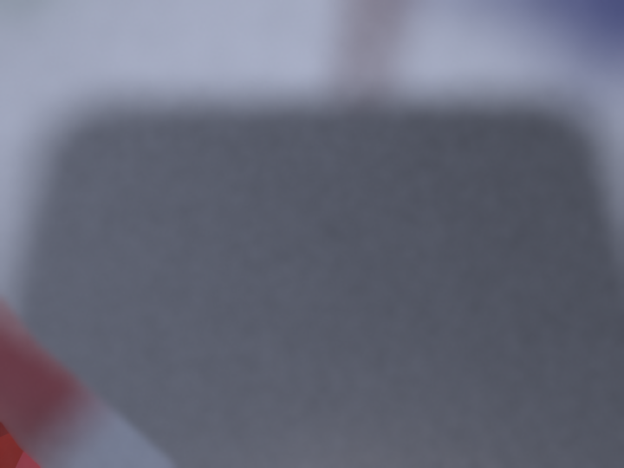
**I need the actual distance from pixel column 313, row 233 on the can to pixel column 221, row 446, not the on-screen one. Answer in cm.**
0.4

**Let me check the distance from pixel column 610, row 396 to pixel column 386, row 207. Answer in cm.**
0.5

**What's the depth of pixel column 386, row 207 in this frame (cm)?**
0.8

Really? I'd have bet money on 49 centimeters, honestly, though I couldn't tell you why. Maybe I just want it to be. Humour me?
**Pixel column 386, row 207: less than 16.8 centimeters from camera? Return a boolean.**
True

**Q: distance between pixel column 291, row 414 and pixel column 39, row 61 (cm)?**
0.8

